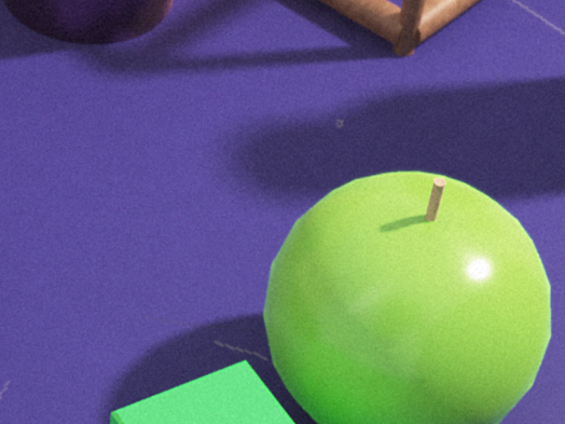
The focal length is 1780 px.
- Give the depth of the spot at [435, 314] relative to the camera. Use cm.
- 36.3 cm
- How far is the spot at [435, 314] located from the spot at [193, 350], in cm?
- 7.5 cm
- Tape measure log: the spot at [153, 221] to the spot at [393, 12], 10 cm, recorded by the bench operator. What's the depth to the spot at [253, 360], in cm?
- 40.4 cm
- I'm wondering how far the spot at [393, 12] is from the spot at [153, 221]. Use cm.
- 10 cm
